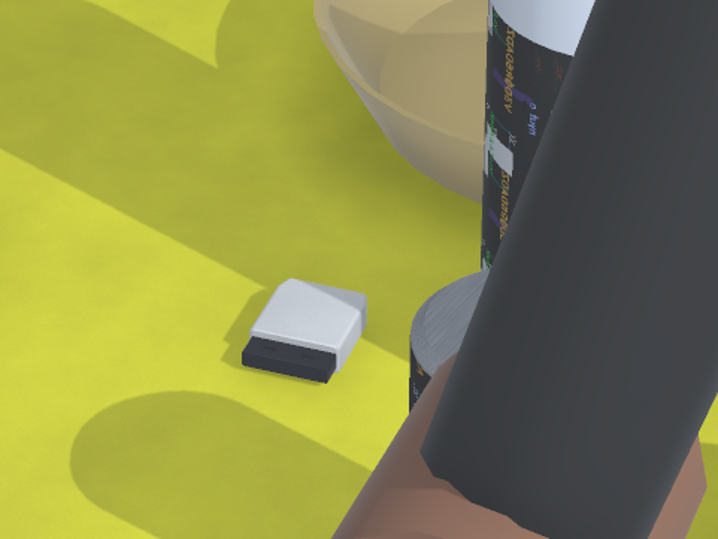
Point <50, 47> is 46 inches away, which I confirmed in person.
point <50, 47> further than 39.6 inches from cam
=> yep
